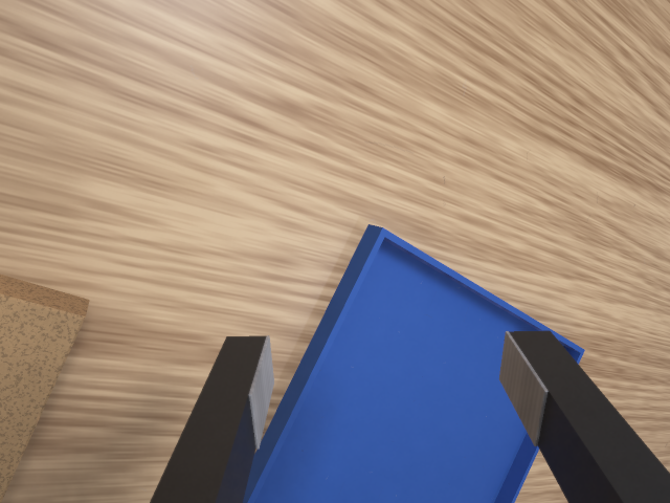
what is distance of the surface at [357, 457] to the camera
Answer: about 262 mm
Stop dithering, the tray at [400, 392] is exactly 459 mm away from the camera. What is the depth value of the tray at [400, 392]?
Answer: 459 mm
